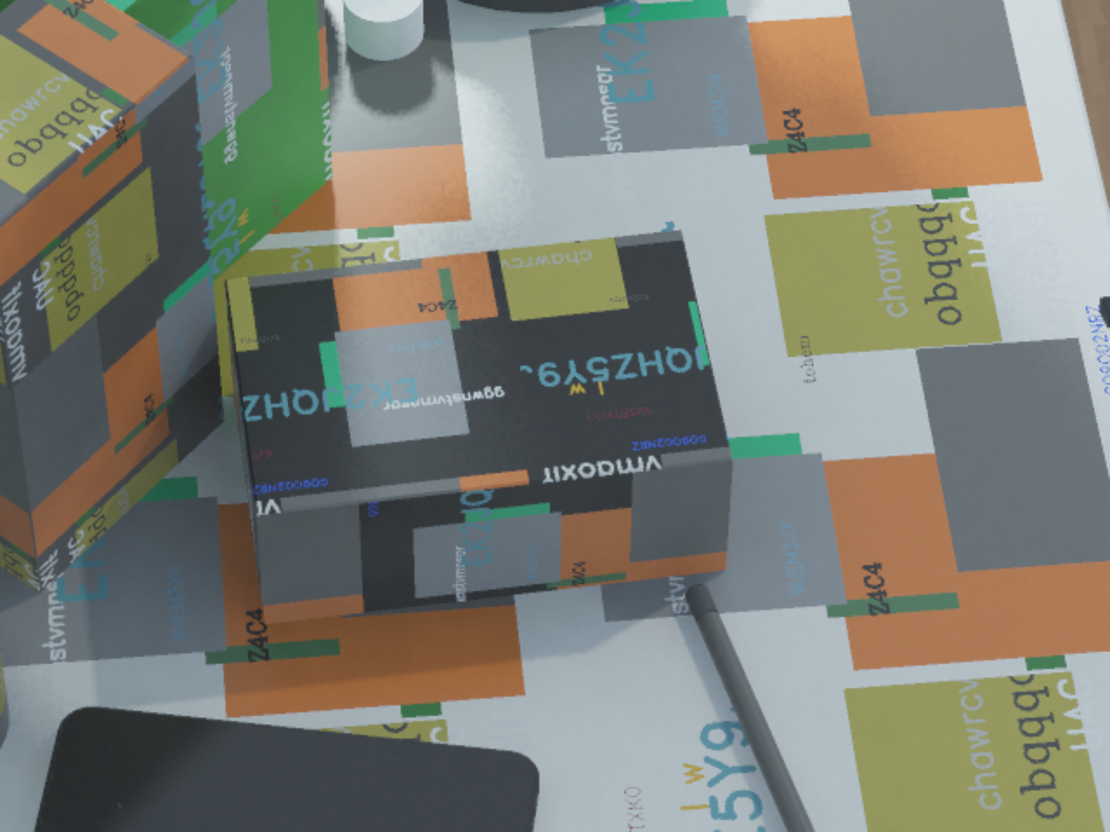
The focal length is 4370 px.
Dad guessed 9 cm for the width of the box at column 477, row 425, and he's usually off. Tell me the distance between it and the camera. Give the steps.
Actual span ≈ 16.0 cm
Endpoints: (242, 452), (717, 396)
Span in the image = √((717 - 242)² + (452 - 396)²) = 478 px
Distance from the camera = focal length · actual span / span in the image = 4370 · 16.0 / 478 = 146.3 cm
